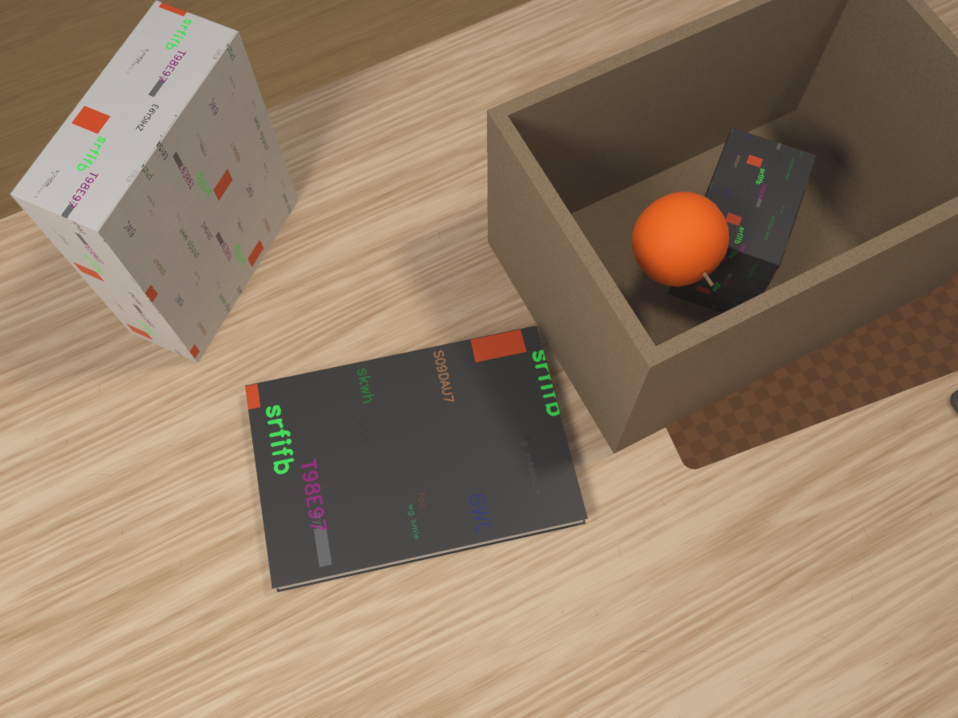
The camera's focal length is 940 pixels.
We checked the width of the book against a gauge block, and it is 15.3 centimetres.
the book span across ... 15.3 centimetres
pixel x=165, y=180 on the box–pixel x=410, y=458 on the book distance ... 24.9 centimetres
